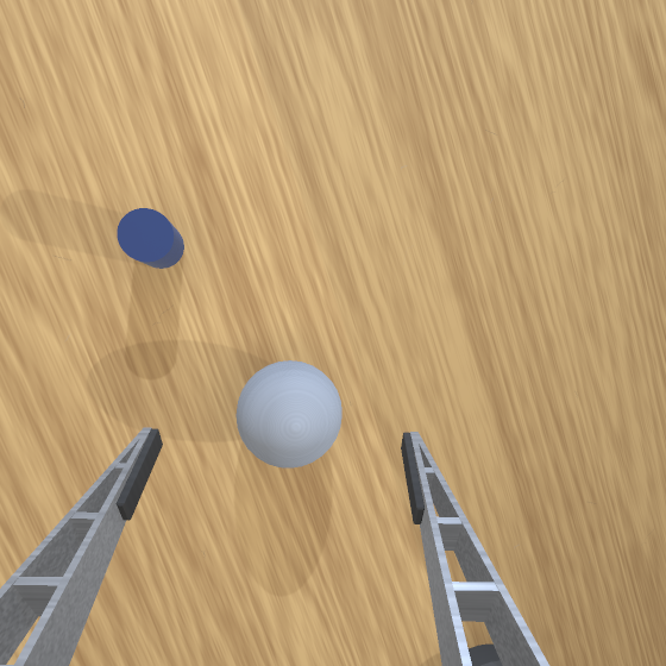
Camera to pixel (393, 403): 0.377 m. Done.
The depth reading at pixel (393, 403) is 0.377 m.
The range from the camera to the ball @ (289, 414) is 0.281 m.
